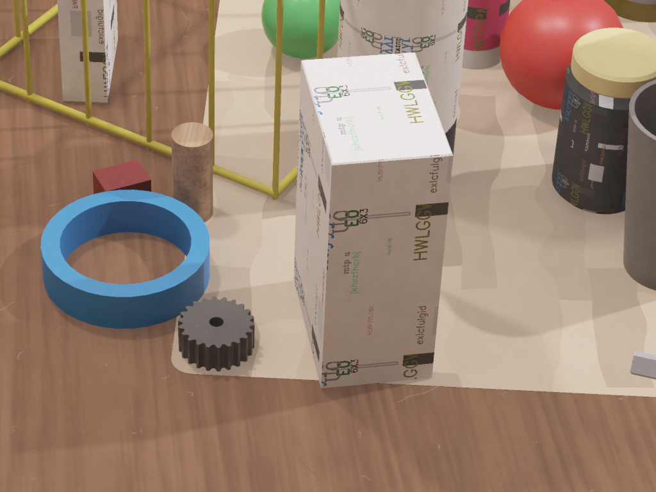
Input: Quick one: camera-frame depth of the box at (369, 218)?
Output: roughly 1054 mm
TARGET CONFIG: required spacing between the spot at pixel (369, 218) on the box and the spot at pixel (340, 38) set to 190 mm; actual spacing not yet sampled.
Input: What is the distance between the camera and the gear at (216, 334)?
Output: roughly 1132 mm
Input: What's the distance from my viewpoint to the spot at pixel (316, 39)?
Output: roughly 1342 mm
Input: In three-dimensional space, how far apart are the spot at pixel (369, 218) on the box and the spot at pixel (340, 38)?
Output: roughly 201 mm
